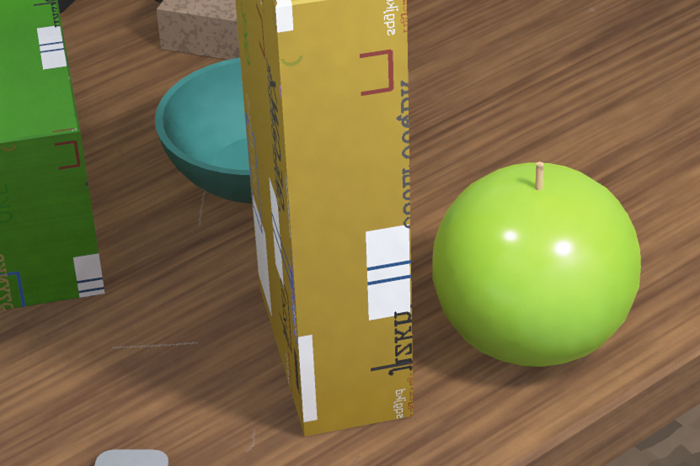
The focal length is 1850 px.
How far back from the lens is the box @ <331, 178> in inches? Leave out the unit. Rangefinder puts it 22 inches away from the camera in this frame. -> 22
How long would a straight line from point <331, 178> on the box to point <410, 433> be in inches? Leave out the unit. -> 4.3
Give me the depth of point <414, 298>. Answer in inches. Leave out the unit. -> 26.7
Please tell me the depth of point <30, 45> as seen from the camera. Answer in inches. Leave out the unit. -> 26.8
